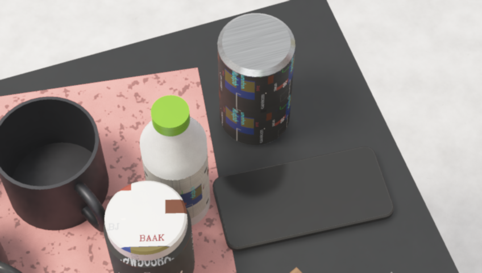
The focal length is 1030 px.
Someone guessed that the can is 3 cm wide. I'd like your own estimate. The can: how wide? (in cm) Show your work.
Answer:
Depth ≈ 89.5 cm
Opposite edges: (219, 80), (292, 78)
Size in the image = sqrt((292 - 219)^2 + (80 - 78)^2) = 73 px
True size = depth * size in the image / focal length = 89.5 * 73 / 1030 = 6.3 cm
